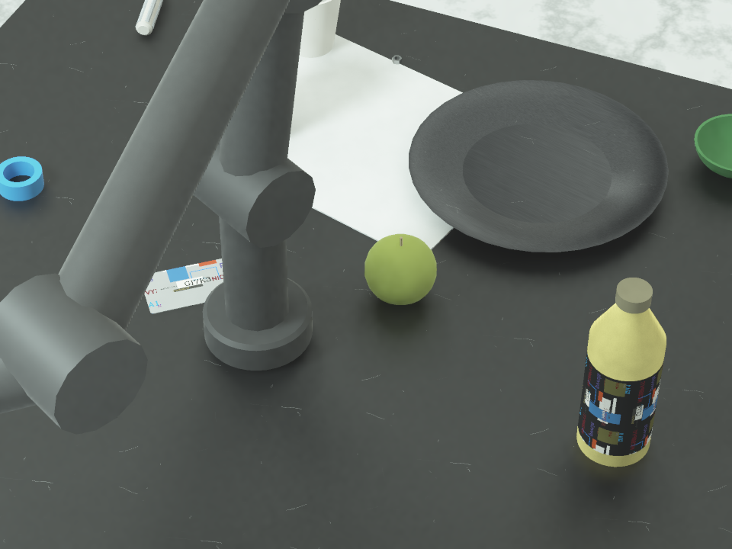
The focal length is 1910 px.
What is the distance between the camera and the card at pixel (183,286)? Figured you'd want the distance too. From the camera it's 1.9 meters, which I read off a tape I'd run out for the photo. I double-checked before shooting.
1.9 meters.

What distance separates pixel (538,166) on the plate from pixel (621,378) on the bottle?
Approximately 0.42 meters.

